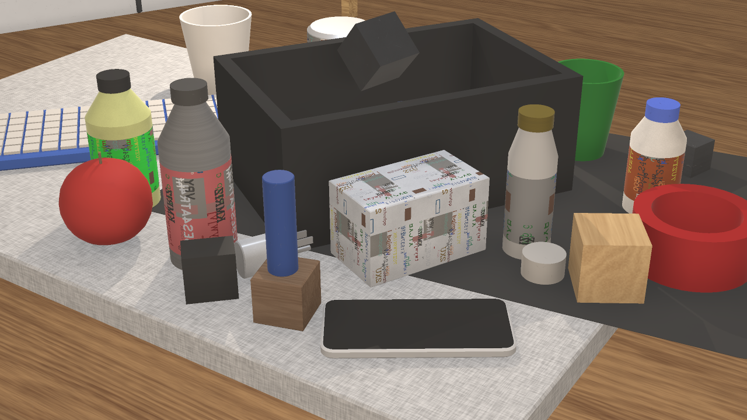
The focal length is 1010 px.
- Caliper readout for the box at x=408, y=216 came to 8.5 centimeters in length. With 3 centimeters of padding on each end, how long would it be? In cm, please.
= 14.5
